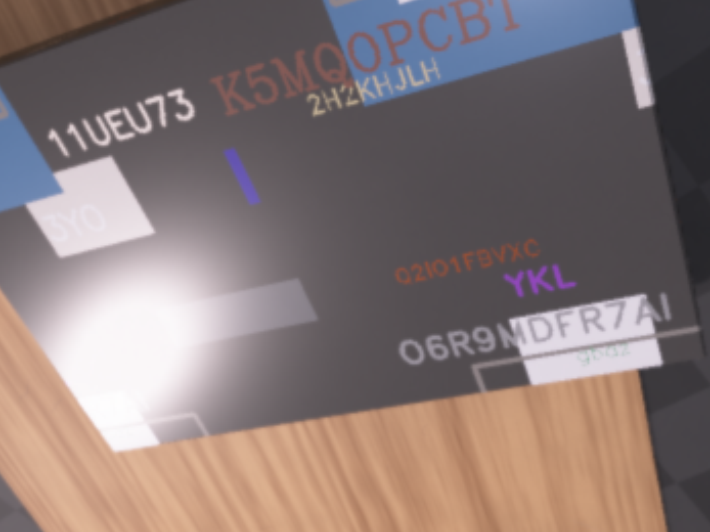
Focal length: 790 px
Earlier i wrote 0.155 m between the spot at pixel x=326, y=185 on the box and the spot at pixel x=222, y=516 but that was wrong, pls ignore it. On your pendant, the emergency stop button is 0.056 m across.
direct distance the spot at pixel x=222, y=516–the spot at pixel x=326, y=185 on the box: 0.189 m
